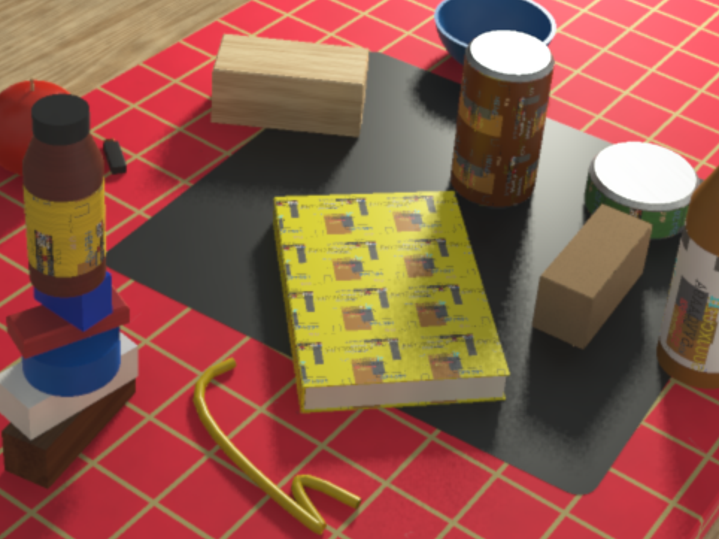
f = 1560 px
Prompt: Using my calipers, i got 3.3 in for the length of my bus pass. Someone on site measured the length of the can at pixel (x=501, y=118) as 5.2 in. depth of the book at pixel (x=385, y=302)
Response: Depth: 41.3 in.

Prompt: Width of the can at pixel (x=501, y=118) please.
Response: 2.5 in

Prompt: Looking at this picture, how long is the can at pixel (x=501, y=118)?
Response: It's 5.2 in long.

